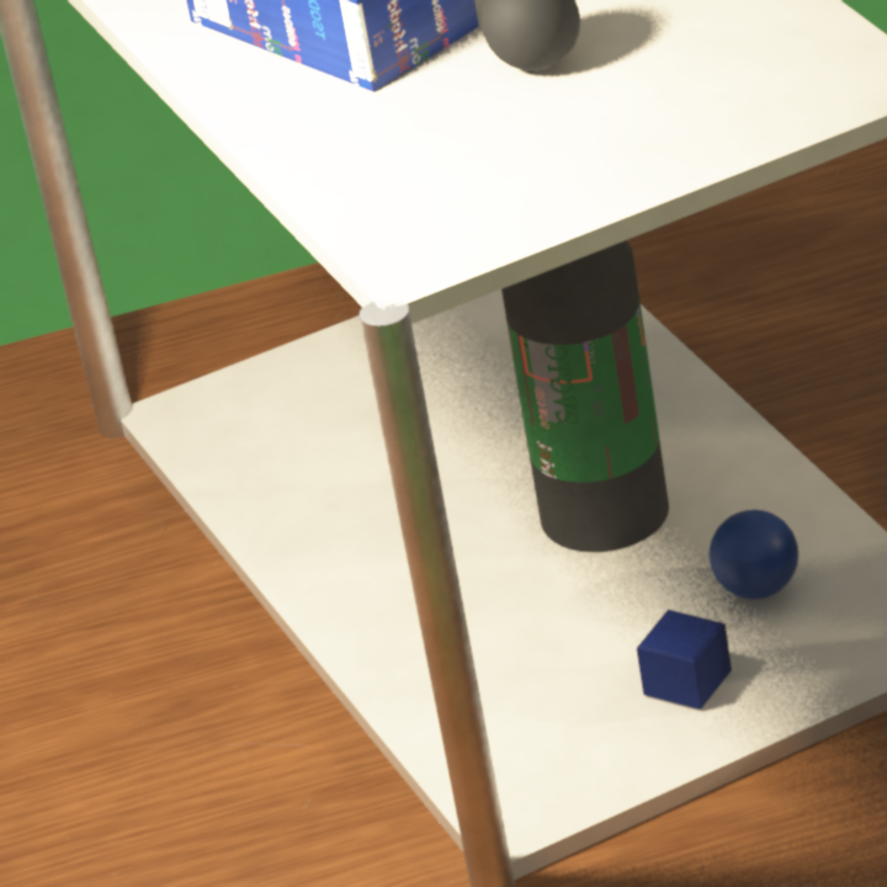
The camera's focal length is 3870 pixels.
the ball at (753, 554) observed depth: 1.7 m
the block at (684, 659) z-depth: 1.7 m
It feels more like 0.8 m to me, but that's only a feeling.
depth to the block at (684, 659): 1.7 m
